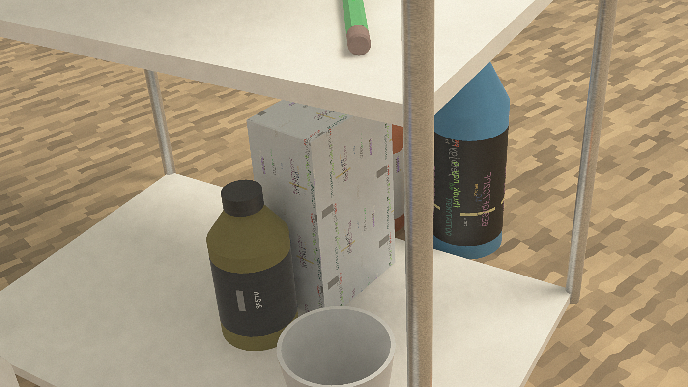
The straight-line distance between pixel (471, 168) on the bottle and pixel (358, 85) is 36 cm.
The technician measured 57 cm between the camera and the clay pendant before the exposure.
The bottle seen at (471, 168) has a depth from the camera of 69 cm.
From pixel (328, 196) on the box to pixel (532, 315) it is 19 cm.
